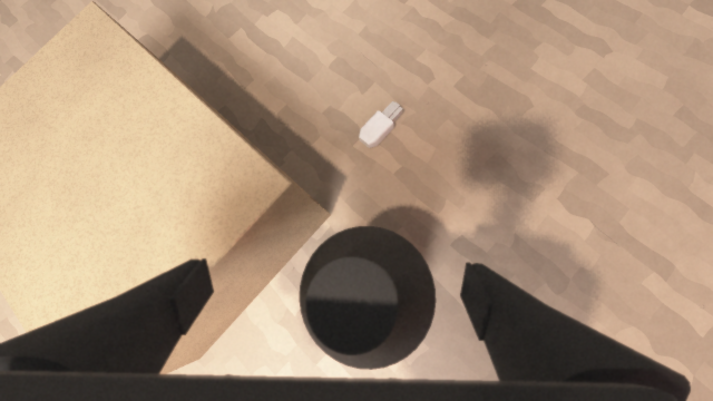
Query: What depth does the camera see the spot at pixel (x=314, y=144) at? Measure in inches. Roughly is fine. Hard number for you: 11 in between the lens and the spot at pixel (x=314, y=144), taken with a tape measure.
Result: That's 11 in.
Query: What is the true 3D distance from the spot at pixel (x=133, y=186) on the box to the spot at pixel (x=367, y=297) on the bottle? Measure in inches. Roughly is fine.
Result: I get 6 in.
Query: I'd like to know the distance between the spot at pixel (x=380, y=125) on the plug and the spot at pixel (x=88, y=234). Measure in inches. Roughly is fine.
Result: I get 8 in.
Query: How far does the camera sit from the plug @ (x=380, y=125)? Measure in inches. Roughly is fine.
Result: It's 10 in away.
